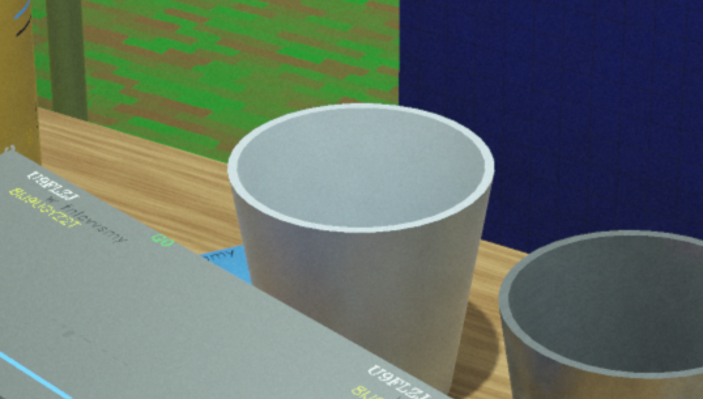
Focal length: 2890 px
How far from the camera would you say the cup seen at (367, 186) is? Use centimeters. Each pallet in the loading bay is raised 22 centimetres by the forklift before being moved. Approximately 100.2 centimetres.
